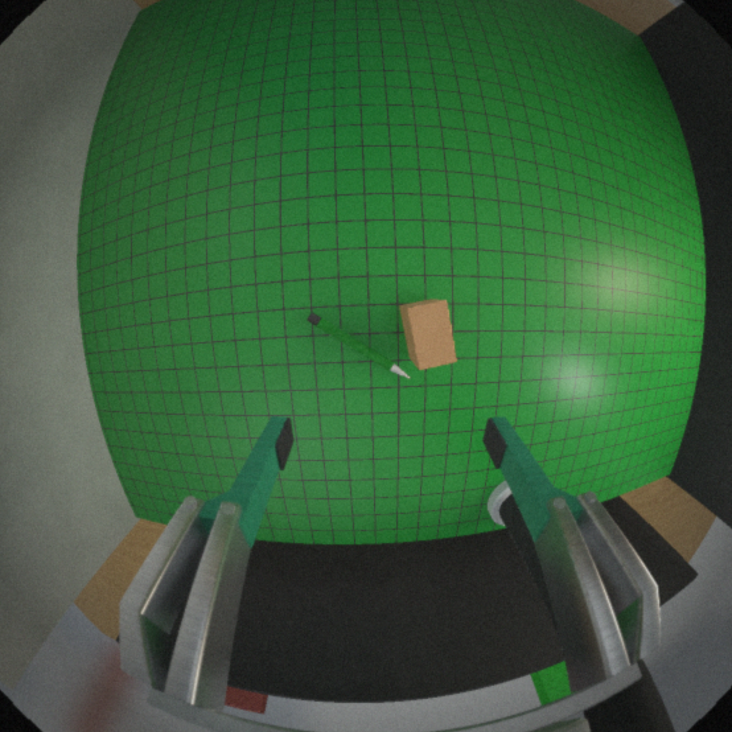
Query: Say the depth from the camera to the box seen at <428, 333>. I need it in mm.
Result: 291
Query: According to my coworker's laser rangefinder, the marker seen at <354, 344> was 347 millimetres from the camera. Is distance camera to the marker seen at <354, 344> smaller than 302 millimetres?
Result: Nope.
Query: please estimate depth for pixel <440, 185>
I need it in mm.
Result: 314
